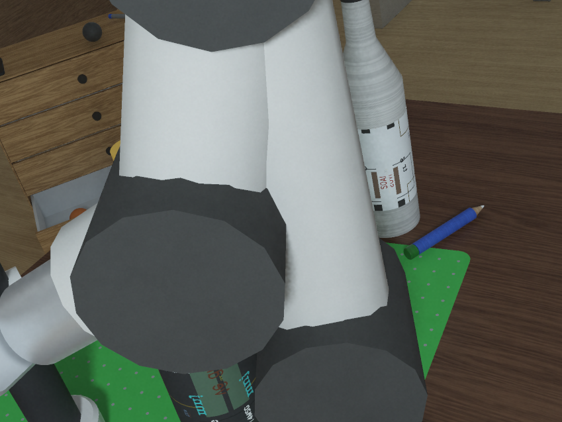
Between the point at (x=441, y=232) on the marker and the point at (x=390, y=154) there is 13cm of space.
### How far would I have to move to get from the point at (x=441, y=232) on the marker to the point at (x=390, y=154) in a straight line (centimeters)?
13cm

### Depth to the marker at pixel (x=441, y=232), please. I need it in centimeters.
101cm

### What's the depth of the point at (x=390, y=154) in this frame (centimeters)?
97cm

